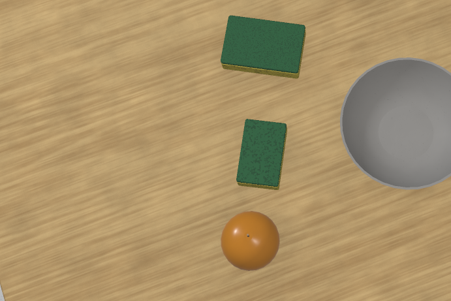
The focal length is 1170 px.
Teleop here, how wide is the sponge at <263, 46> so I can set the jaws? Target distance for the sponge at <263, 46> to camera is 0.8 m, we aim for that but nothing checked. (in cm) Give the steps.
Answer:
Distance from the camera ≈ 159.2 cm
Endpoints: (259, 73), (266, 20)
Size in pixels = √((266 − 259)² + (73 − 20)²) = 53 px
True size = distance from the camera × size in pixels / focal length = 159.2 × 53 / 1170 = 7.2 cm
